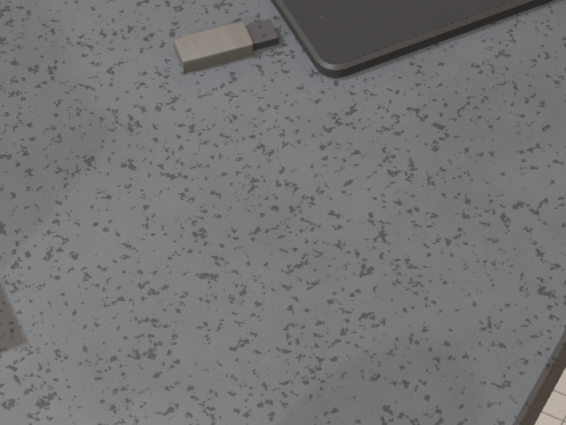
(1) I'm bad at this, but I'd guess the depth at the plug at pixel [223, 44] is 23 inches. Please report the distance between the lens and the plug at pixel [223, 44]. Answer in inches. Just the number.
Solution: 32.1
